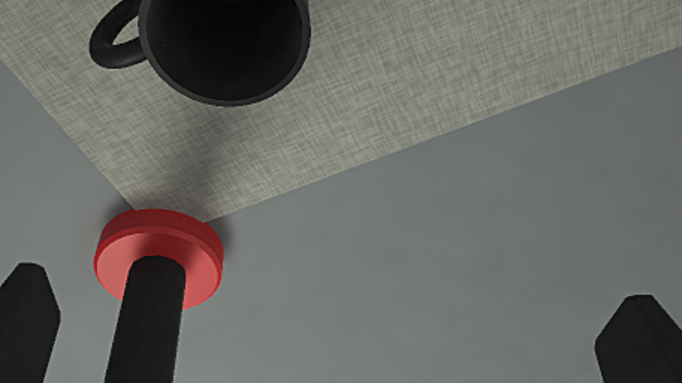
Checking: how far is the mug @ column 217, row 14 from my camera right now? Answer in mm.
Approx. 312 mm
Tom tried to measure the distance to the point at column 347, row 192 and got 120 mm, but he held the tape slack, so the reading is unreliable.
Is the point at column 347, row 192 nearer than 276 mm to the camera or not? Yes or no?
No
